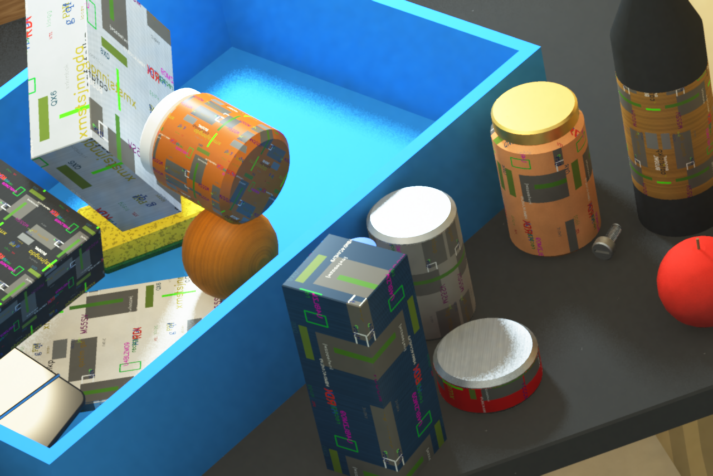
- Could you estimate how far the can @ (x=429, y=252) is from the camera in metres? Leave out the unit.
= 2.52
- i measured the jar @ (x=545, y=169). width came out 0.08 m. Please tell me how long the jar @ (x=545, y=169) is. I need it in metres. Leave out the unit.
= 0.15
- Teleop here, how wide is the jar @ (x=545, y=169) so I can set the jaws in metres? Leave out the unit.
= 0.08
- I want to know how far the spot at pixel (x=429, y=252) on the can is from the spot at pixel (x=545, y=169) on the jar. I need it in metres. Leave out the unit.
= 0.13
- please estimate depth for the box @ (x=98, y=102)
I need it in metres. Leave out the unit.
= 2.71
